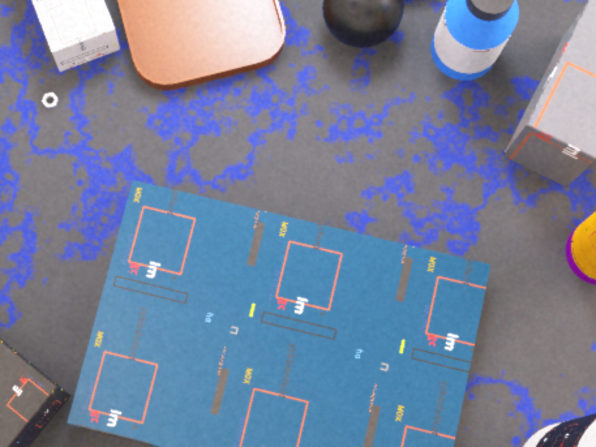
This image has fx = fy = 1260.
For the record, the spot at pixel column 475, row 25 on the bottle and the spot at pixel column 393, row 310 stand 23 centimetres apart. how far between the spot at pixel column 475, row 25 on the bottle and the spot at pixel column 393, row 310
23 centimetres.
